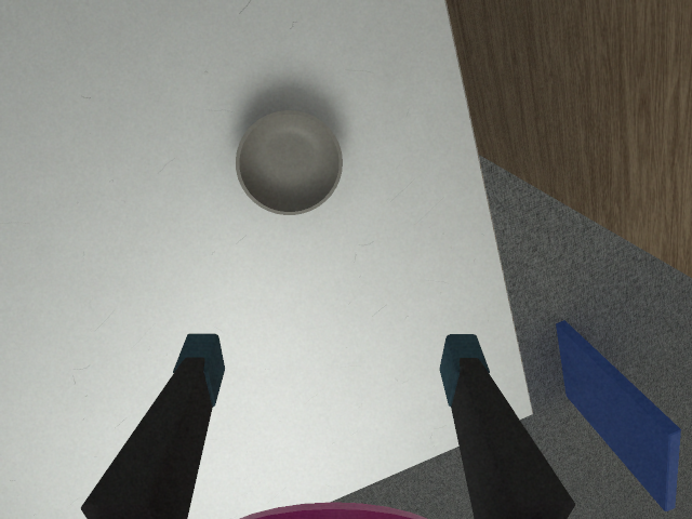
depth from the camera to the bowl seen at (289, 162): 37 cm
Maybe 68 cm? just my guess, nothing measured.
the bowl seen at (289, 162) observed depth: 37 cm
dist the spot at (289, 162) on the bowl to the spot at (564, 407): 228 cm
